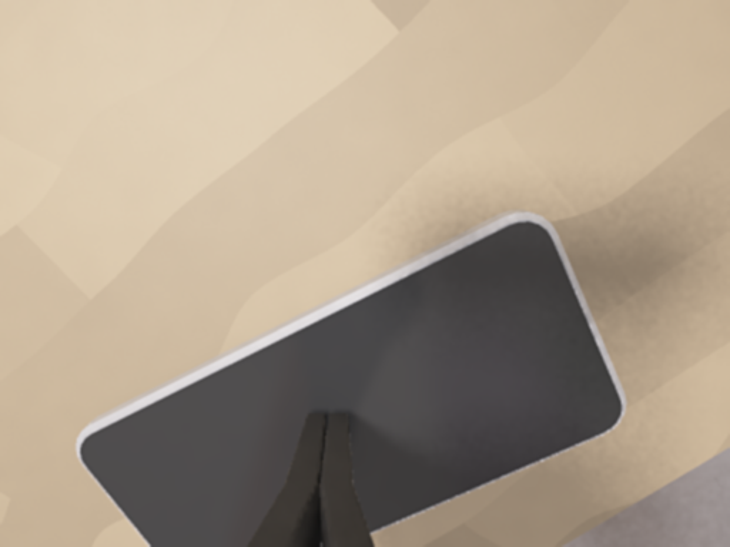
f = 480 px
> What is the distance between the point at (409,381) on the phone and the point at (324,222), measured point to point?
approx 5.1cm
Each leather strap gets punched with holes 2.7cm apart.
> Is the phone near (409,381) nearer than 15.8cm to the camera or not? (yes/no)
Yes.
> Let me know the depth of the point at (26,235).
I'd say 13.3cm.
